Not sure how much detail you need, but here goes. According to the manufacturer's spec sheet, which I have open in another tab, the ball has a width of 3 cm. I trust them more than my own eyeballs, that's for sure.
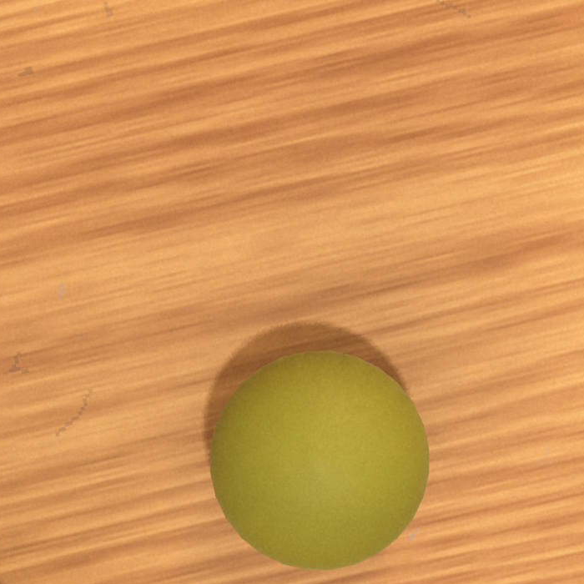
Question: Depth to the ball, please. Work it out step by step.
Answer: Physical size = 3.0 cm (given)
Endpoints: (210, 460), (428, 460)
Apparent size = 428 - 210 = 218 px
Focal length: about 2040 px
Depth = focal length * physical size / apparent size = 2040 * 3.0 / 218 = 28.1 cm
